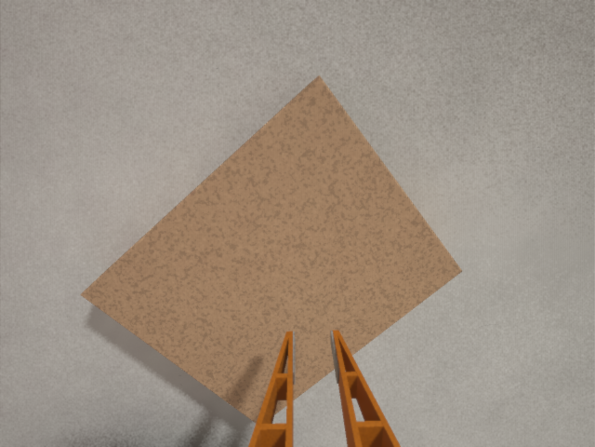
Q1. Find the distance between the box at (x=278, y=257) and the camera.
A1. 13.1 cm.

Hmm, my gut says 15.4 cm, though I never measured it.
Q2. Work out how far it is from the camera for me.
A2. 13.1 cm.

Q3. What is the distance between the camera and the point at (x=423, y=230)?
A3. 13.5 cm.

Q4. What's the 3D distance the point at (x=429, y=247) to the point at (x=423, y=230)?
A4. 0.9 cm.

